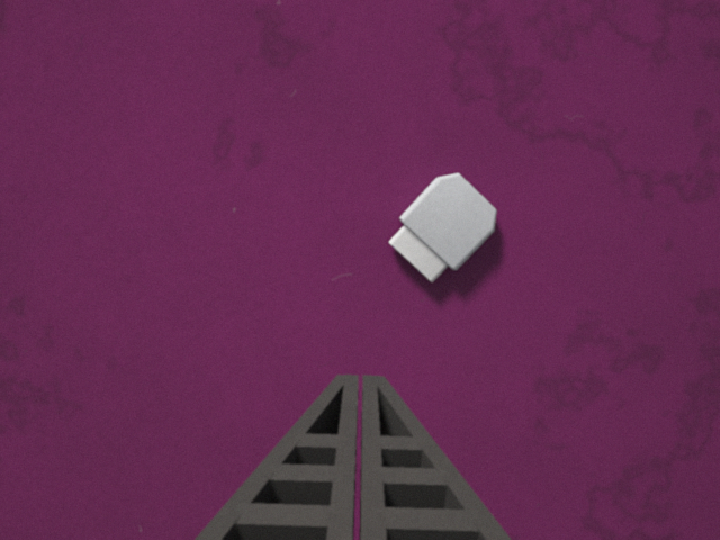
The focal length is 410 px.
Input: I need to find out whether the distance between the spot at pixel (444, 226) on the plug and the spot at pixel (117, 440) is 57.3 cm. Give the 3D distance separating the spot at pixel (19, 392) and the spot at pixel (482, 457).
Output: 19.1 cm.
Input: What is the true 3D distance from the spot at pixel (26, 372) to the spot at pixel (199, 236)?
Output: 9.2 cm.
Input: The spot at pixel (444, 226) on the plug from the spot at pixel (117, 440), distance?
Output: 15.9 cm.
